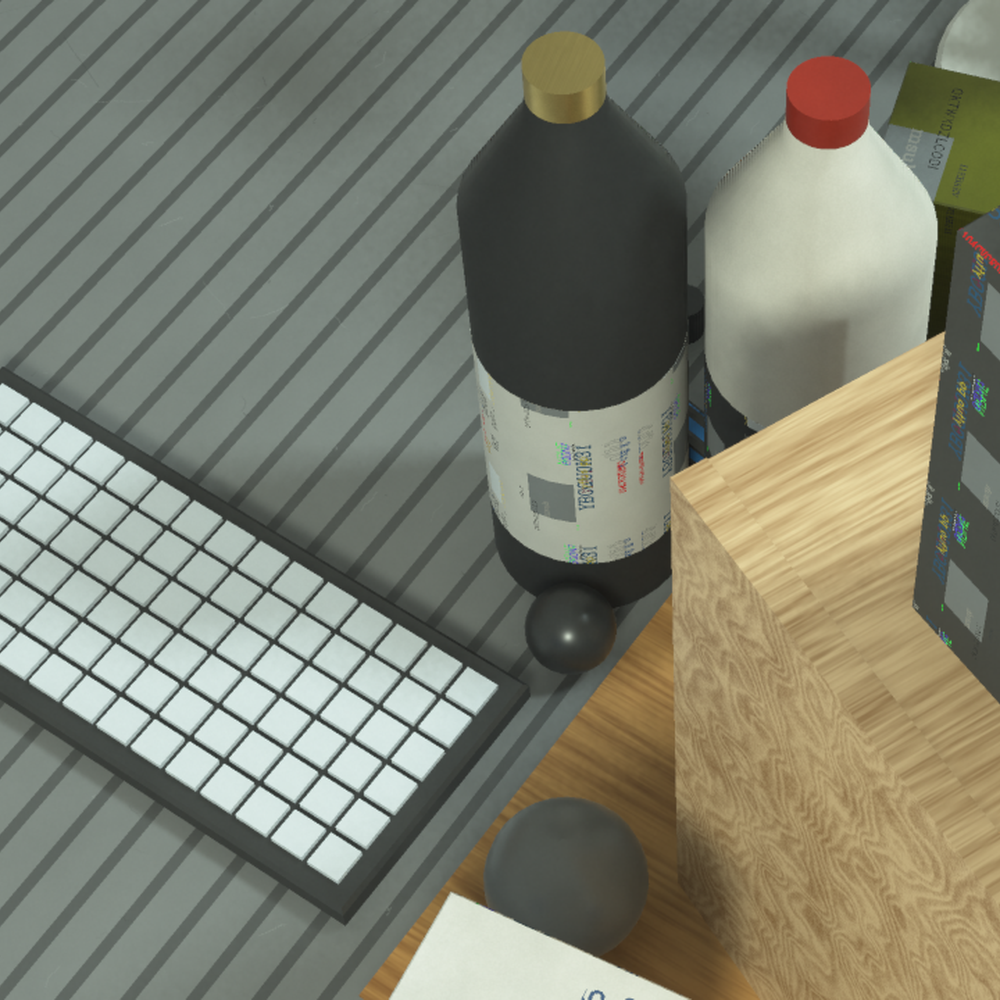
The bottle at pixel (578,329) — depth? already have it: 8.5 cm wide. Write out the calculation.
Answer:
Actual size = 8.5 cm (as stated)
Edges: (469, 321), (687, 318)
Size in pixels = sqrt((687 - 469)**2 + (321 - 318)**2) = 218 px
Focal length ~ 2850 px
Distance from the camera = focal length * actual size / size in pixels = 2850 * 8.5 / 218 = 111.1 cm
